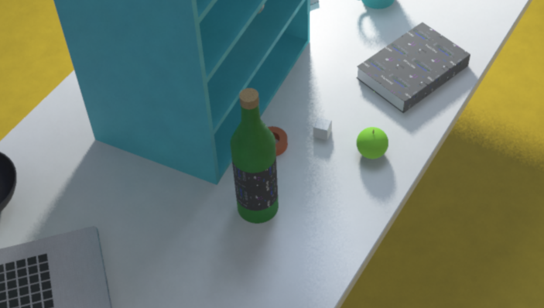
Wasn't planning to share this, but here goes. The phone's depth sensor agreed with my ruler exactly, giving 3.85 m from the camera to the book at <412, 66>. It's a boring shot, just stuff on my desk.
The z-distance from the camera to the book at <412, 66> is 3.85 m.
